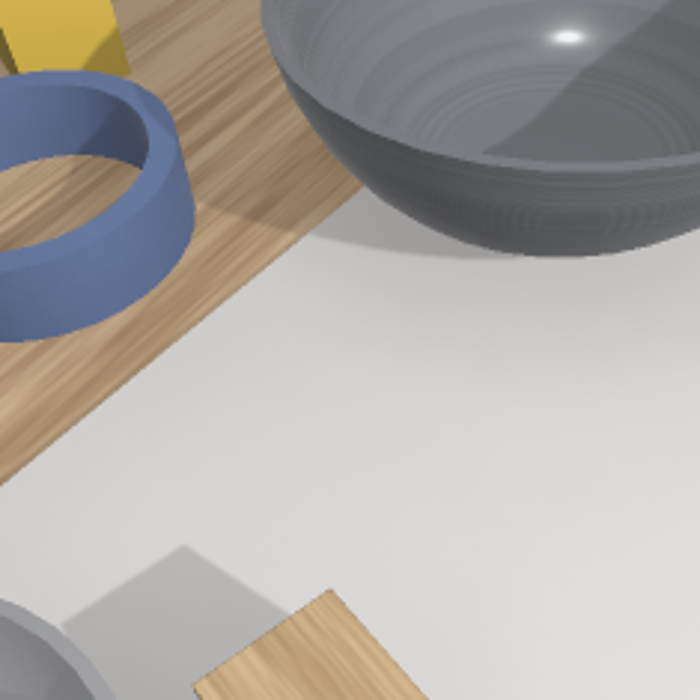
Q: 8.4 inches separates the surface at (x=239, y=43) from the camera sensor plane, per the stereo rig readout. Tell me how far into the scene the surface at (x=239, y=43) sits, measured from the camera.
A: That's given as 8.4 inches.
